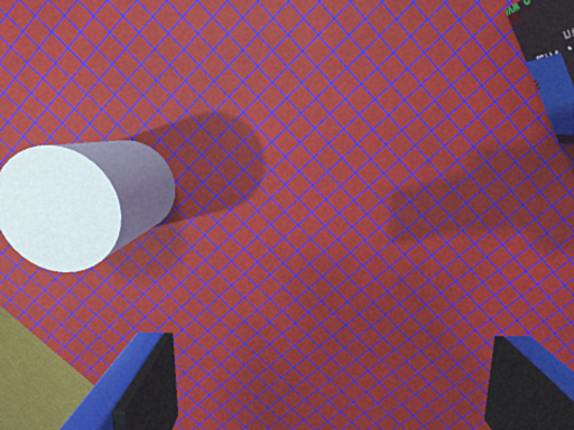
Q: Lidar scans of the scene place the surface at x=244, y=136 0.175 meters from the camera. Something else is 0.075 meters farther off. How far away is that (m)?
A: 0.25 meters
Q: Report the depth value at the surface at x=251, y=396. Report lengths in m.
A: 0.208 meters
